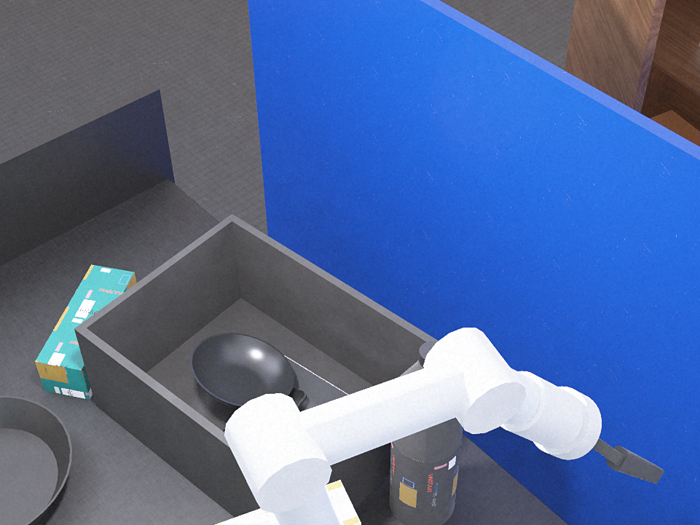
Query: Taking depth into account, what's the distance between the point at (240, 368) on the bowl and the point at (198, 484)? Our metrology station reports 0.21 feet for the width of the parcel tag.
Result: 0.6 feet.
